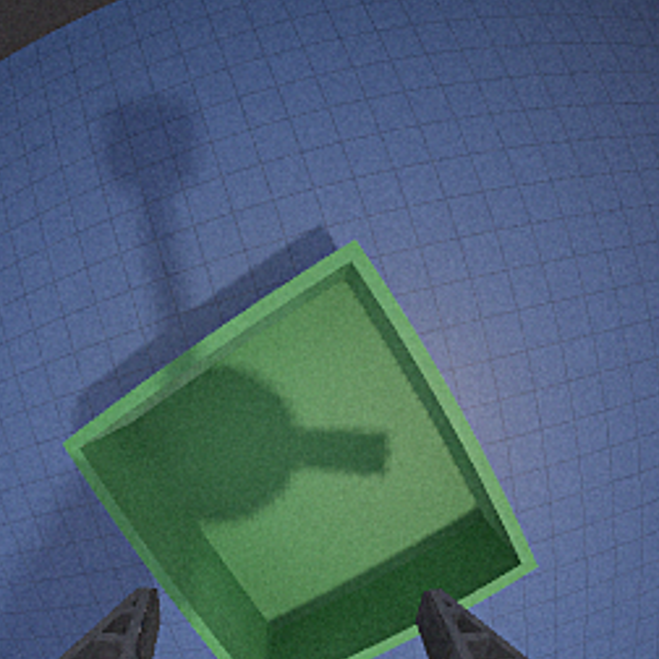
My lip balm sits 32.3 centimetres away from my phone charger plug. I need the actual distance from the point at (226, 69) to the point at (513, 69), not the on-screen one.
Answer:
18.9 centimetres
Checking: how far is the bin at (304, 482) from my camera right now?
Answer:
29.1 centimetres
